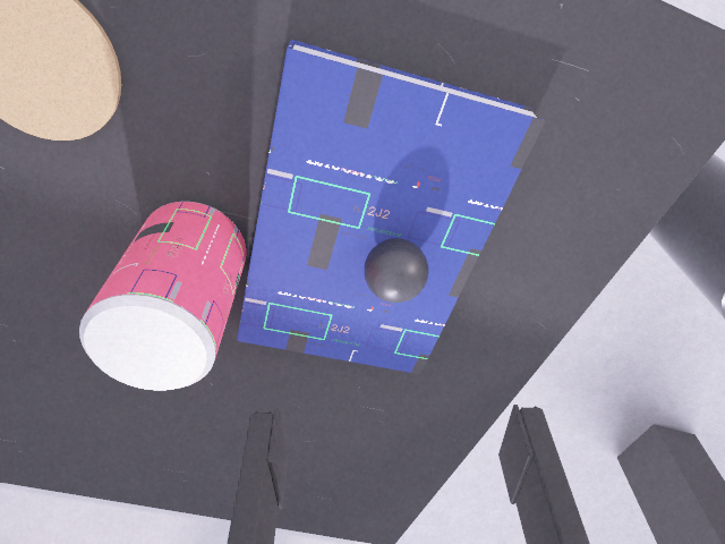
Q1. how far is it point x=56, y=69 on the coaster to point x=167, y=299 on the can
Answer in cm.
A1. roughly 15.4 centimetres

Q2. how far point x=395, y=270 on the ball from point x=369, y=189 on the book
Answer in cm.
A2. roughly 5.5 centimetres

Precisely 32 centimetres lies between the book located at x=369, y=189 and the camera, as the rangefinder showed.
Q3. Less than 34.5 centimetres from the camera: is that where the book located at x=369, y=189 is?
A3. yes

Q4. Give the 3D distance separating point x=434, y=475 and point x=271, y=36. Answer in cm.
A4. roughly 46 centimetres

